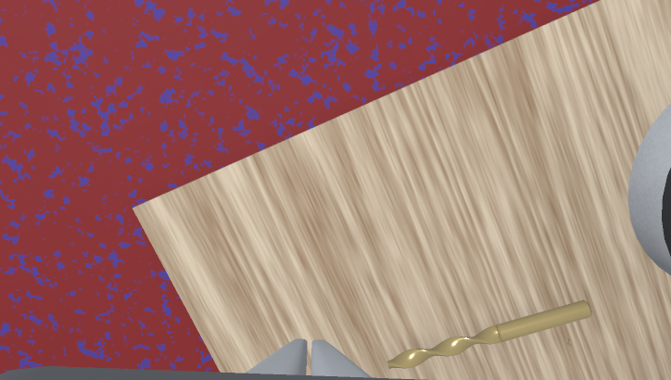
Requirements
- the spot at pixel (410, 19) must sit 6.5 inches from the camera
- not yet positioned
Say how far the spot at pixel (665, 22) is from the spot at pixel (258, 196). 4.3 inches
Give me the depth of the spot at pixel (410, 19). 5.7 inches
